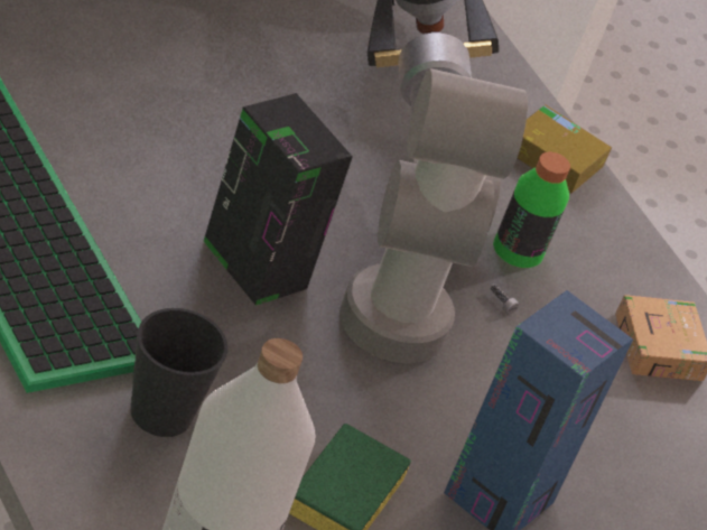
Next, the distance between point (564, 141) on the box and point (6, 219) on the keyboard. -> 0.6 m.
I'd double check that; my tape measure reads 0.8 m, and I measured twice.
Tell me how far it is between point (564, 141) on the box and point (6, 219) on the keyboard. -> 0.8 m.
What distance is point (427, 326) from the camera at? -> 2.9 m.
